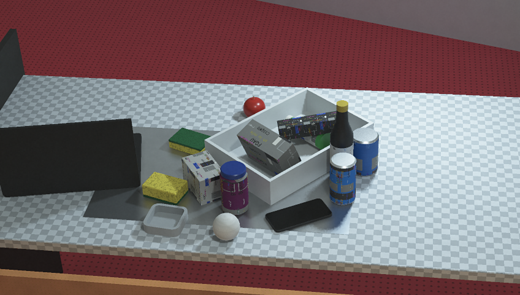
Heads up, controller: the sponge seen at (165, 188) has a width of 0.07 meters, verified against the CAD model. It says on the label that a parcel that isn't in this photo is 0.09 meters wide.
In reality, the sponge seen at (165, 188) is 0.07 meters wide.
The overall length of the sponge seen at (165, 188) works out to 0.11 meters.
